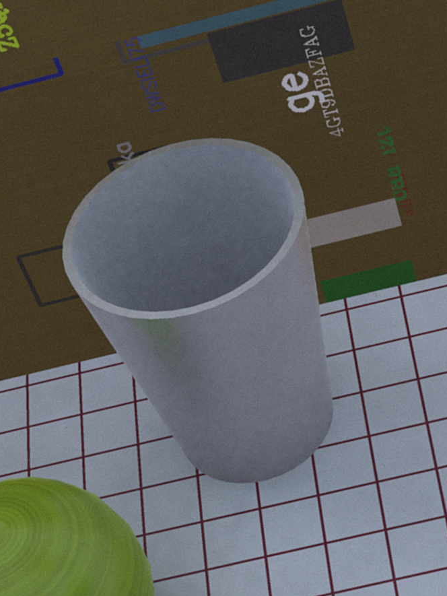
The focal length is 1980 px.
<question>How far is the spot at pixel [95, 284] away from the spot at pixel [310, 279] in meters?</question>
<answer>0.072 m.</answer>
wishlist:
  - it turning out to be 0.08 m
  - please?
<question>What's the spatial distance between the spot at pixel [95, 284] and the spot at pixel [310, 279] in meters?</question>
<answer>0.072 m.</answer>
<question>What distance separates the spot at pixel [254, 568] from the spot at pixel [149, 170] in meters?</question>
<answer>0.138 m.</answer>
